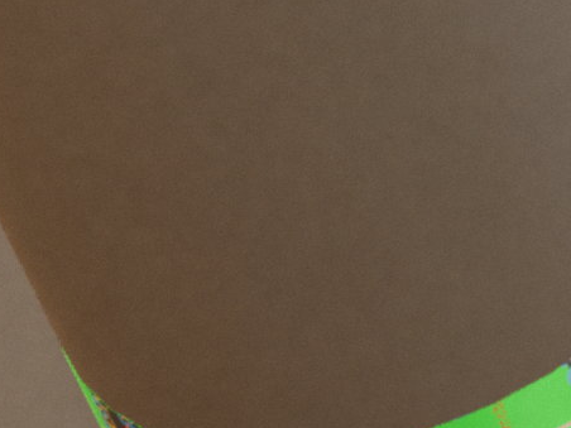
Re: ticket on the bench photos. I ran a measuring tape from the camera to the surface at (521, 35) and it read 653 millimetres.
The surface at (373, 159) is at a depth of 651 millimetres.
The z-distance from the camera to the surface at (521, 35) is 653 millimetres.
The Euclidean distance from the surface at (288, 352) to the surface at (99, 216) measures 33 millimetres.
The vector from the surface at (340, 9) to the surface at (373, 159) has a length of 25 millimetres.
